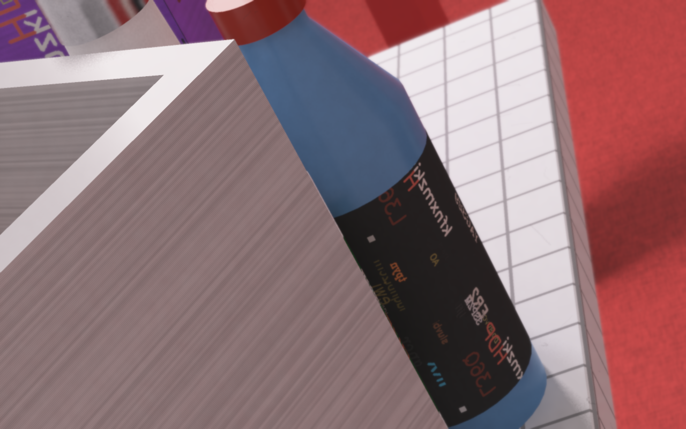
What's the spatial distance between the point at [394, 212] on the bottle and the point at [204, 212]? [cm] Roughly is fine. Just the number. 16
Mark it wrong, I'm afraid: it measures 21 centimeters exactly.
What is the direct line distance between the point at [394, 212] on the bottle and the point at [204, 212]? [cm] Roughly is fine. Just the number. 21
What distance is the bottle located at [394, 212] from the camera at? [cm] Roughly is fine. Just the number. 73
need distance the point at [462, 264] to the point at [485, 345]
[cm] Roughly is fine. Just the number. 4
